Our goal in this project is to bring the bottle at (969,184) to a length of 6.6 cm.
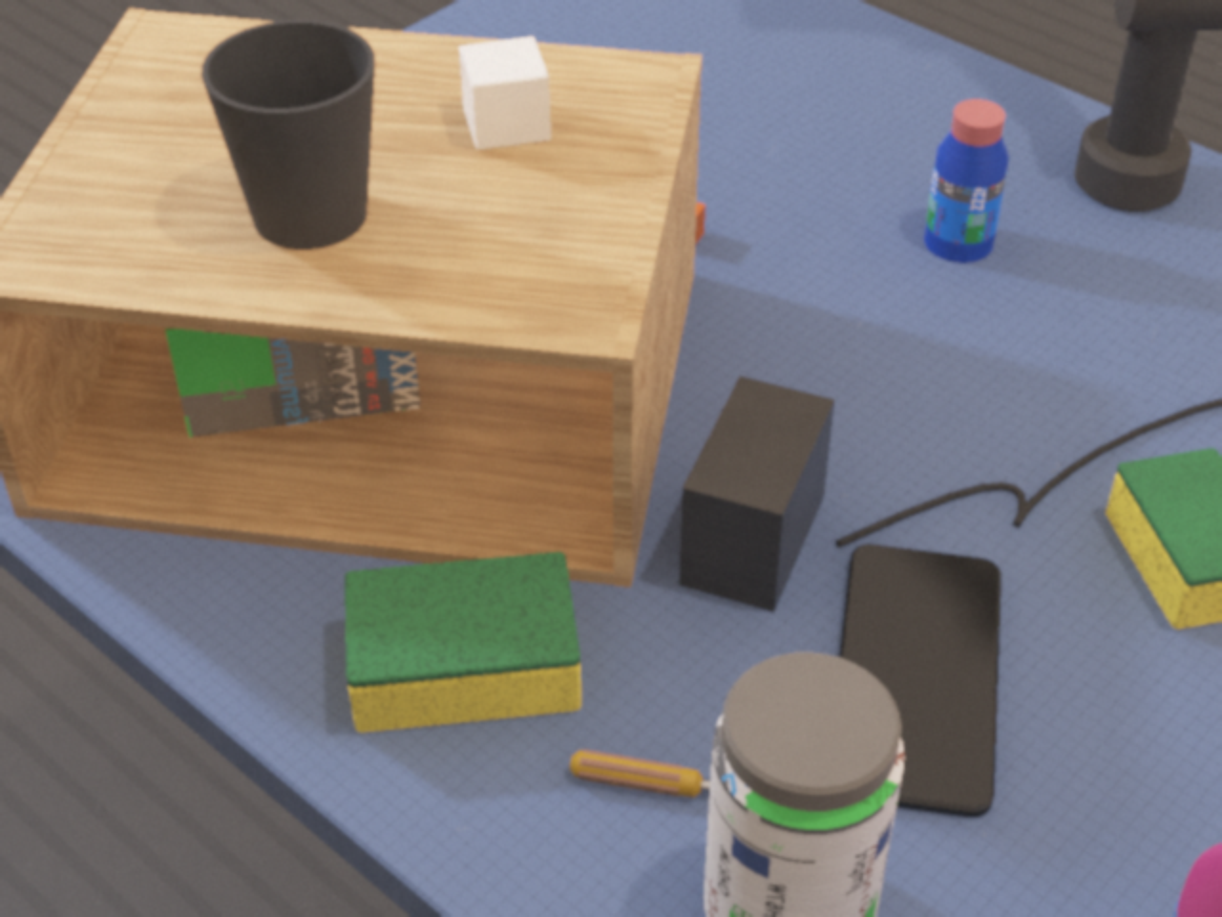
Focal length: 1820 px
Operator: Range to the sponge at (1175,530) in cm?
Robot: 91.1 cm from the camera.
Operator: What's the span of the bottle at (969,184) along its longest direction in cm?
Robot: 10.2 cm.
